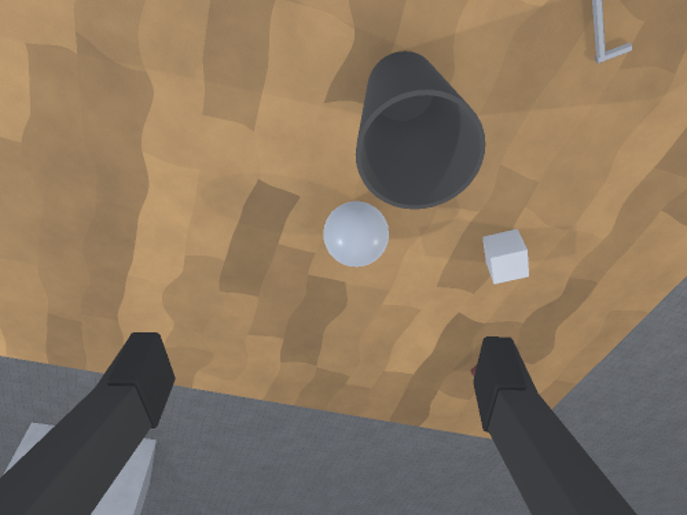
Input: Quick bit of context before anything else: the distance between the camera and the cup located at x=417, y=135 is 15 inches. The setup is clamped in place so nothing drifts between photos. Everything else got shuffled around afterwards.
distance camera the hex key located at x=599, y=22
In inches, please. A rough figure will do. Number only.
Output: 14
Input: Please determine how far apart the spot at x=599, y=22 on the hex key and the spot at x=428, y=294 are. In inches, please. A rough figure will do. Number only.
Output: 11
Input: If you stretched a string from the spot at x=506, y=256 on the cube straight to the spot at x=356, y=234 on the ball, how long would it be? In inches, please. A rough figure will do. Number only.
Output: 6
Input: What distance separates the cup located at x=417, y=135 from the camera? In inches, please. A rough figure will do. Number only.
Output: 15
